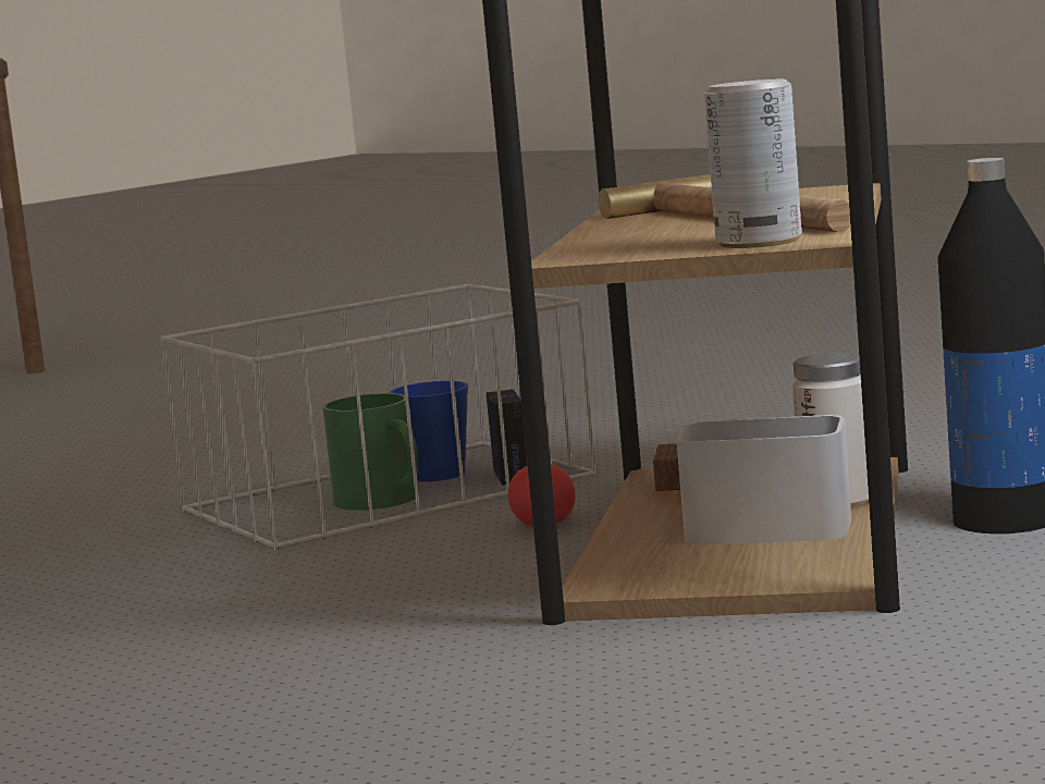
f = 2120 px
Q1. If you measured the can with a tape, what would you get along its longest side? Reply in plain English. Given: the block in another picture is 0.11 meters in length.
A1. The span of the can along its longest direction is 0.12 meters.

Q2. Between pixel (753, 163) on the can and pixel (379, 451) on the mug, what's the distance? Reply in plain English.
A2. In the real scene, pixel (753, 163) on the can and pixel (379, 451) on the mug are separated by 0.63 meters, point to point.

